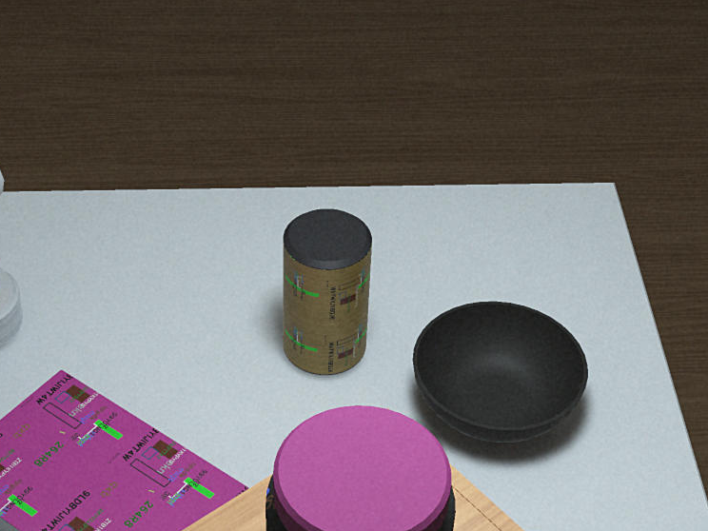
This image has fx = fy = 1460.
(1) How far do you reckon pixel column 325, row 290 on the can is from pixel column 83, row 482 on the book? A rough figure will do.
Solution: 22 cm
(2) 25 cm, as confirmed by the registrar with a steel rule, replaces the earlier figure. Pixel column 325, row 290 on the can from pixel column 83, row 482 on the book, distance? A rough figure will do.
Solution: 25 cm
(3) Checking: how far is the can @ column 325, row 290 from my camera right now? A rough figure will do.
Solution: 121 cm
